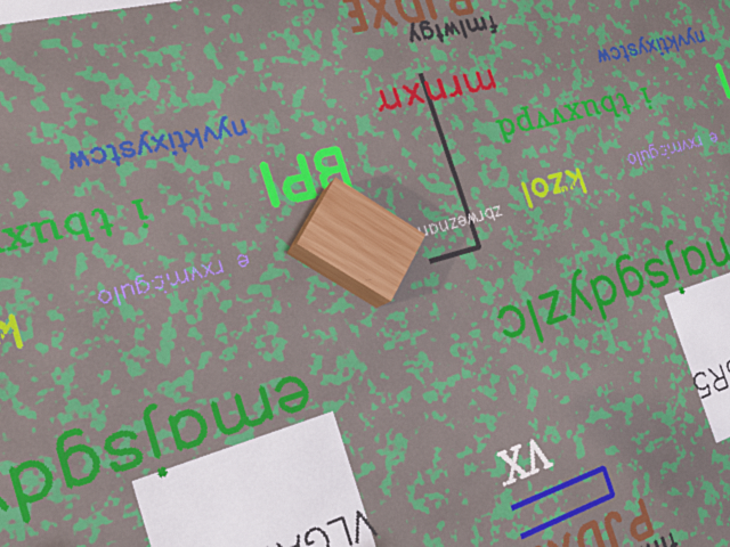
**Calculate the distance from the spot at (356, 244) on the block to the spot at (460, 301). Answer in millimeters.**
41

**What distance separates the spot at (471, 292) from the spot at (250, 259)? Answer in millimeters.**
69

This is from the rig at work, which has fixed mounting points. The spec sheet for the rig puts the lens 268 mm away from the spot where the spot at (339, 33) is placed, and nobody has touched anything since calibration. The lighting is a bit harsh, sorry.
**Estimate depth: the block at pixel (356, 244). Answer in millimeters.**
242

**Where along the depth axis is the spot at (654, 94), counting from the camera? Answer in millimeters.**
303

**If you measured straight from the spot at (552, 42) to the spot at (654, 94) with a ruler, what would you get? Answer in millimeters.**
43

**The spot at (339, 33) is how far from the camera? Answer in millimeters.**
268

